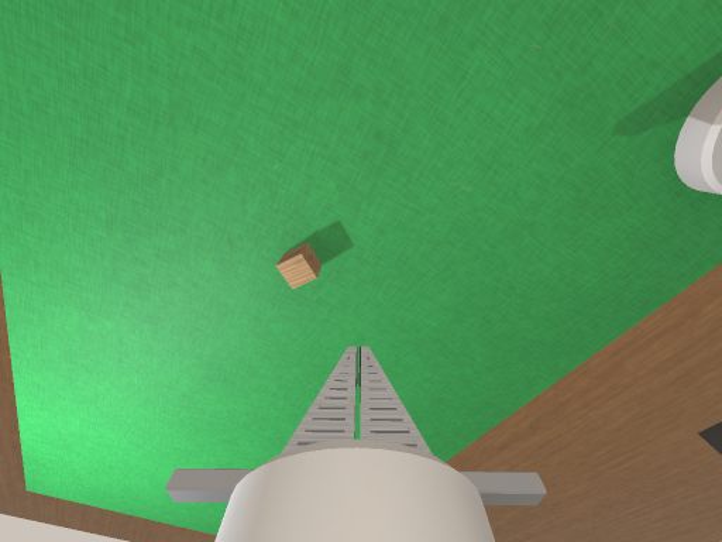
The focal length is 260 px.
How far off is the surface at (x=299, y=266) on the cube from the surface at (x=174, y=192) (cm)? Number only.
11.6

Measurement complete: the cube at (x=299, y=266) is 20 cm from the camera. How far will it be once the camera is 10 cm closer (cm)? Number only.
10

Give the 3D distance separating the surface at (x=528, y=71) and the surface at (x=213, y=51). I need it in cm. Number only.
19.2

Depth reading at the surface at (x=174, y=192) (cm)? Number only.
20

